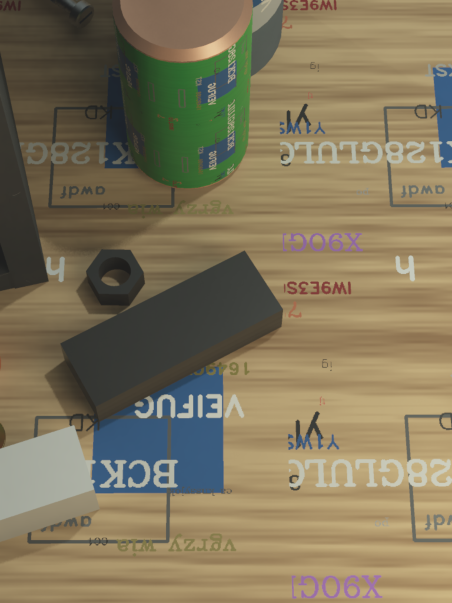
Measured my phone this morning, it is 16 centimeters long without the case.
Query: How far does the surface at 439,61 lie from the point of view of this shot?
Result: 74.8 centimeters
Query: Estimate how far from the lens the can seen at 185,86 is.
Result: 62.1 centimeters
